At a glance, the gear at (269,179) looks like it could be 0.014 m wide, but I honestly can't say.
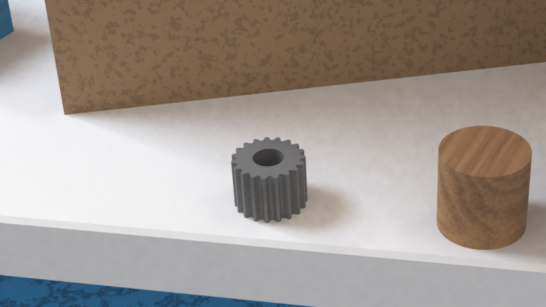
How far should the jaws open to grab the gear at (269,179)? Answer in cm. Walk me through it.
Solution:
Distance ≈ 45.6 cm
Endpoints: (233, 181), (306, 178)
Size in pixels = √((306 - 233)² + (181 - 178)²) = 73 px
Focal length ≈ 1240 px
Actual size = distance · size in pixels / focal length = 45.6 · 73 / 1240 = 2.7 cm
